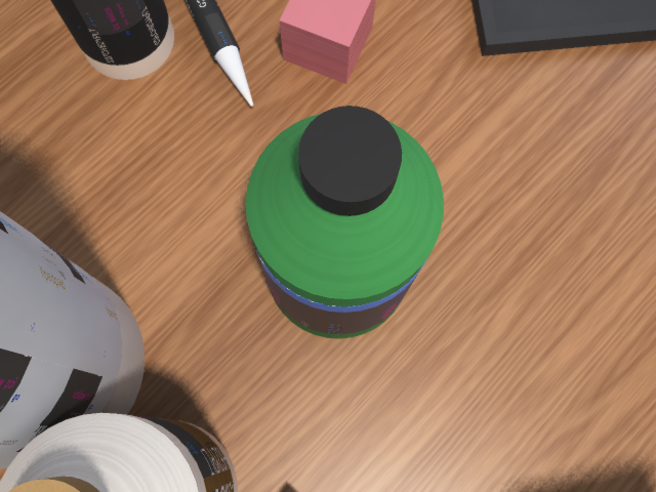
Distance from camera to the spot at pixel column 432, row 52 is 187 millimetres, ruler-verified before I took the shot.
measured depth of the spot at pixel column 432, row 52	187 millimetres
